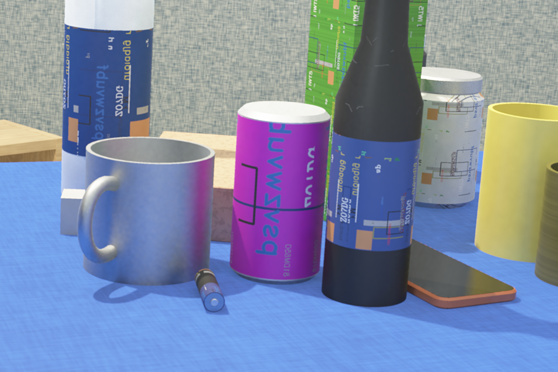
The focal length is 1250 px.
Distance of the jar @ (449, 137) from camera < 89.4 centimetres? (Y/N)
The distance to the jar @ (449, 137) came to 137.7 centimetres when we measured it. N.
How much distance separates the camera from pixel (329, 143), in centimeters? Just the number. 129.9
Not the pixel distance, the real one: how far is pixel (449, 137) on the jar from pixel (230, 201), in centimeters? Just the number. 29.8
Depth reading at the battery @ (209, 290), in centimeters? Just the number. 101.5
